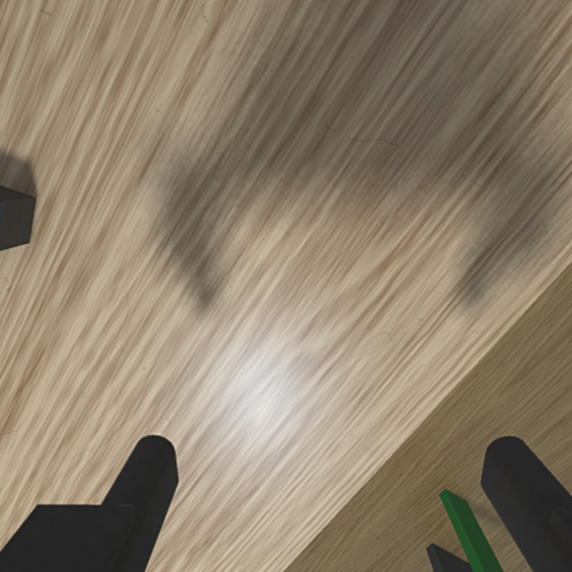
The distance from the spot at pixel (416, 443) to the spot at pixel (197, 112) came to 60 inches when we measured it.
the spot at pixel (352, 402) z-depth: 7.7 inches
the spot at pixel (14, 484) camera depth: 8.5 inches
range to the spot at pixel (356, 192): 6.4 inches
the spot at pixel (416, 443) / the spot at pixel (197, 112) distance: 60 inches
